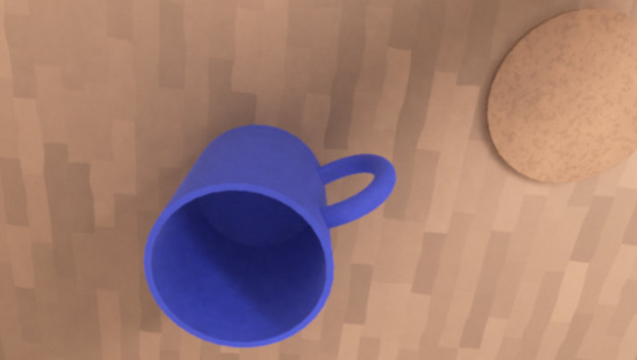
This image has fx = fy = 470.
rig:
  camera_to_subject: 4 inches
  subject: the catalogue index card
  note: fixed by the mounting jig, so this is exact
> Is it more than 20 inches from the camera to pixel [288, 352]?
No
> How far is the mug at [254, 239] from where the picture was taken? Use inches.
11
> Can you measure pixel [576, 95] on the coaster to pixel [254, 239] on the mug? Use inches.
8
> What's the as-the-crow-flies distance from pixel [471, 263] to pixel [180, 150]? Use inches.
8
